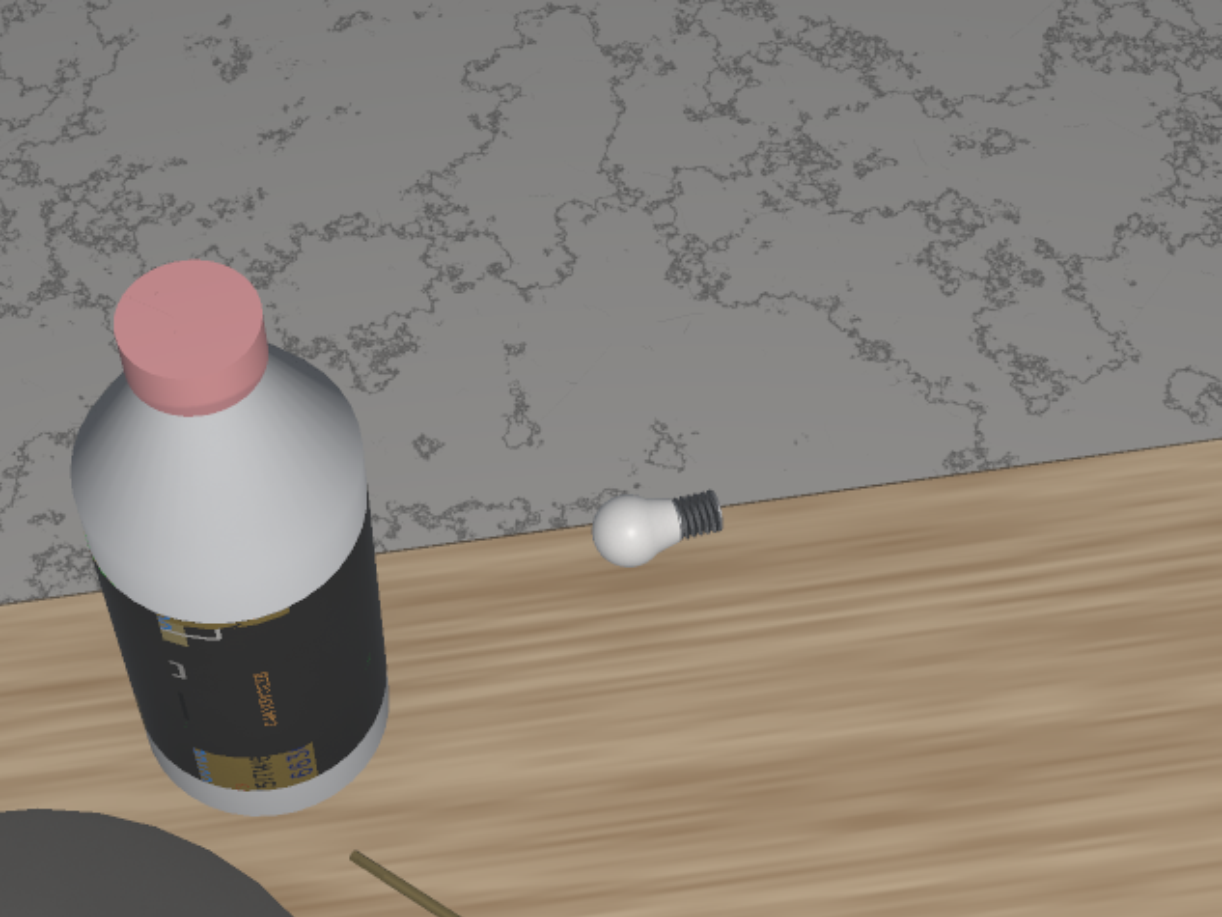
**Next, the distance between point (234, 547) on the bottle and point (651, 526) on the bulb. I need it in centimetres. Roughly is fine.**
About 16 centimetres

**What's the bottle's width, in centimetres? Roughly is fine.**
About 6 centimetres

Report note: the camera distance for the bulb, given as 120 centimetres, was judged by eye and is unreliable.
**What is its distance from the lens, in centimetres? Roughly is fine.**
About 60 centimetres

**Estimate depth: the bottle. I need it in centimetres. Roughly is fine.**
About 47 centimetres

